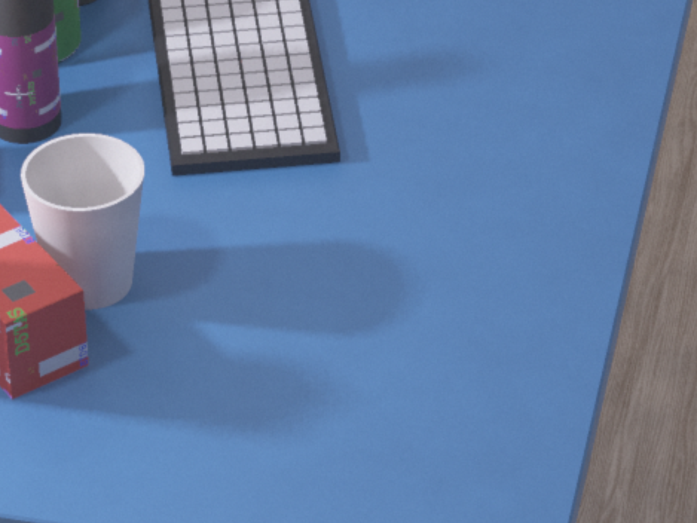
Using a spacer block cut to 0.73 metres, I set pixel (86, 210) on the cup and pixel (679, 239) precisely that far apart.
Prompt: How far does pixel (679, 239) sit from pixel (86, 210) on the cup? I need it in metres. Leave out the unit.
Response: 0.73

